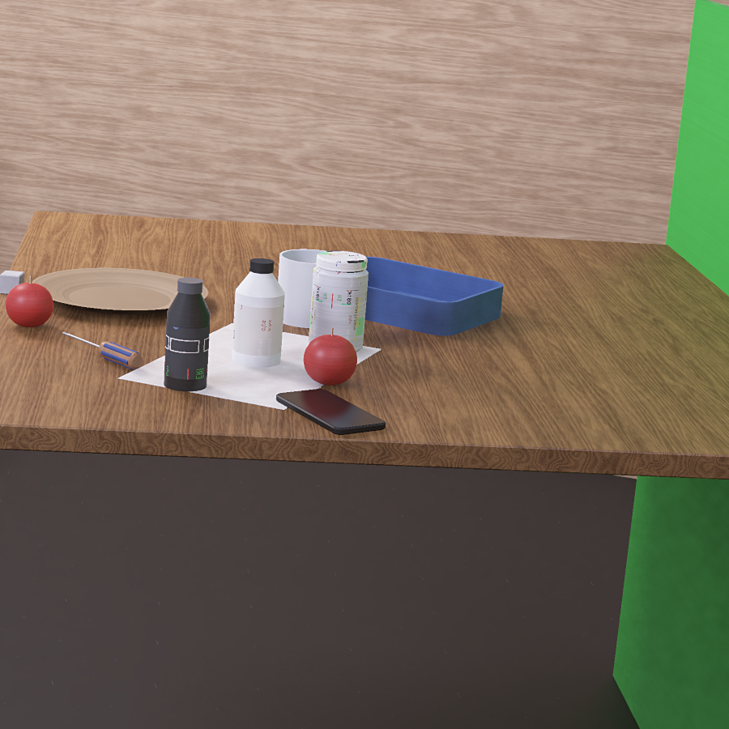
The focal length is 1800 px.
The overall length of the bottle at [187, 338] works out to 0.13 meters.
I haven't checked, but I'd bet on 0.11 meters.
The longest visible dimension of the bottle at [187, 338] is 0.13 meters.
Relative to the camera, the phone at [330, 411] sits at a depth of 2.06 meters.
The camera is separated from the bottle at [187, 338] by 2.11 meters.
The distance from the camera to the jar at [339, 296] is 2.3 meters.
